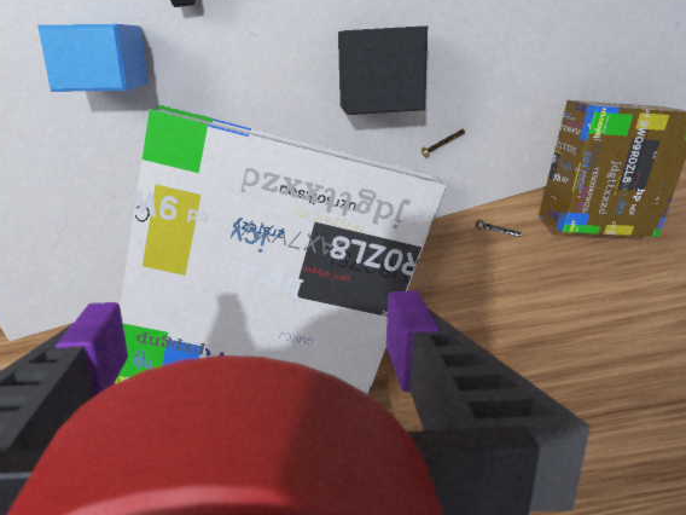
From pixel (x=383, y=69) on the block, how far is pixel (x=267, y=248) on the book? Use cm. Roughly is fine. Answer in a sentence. Going straight from pixel (x=383, y=69) on the block to pixel (x=267, y=248) on the book covers 10 cm.
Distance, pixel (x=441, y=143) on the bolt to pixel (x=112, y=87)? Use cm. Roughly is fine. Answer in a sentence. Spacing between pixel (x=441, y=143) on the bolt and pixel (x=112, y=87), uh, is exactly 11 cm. The Euclidean distance from pixel (x=441, y=143) on the bolt to pixel (x=112, y=87) measures 11 cm.
